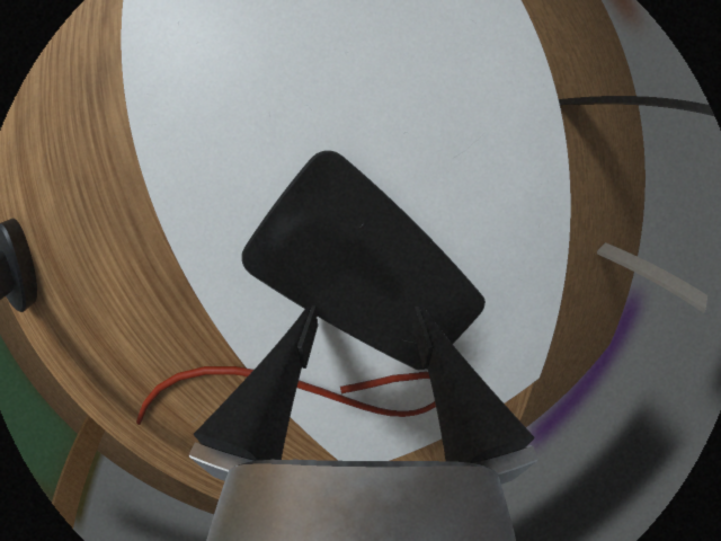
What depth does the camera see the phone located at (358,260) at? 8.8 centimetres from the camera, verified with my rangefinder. The answer is 8.8 centimetres.
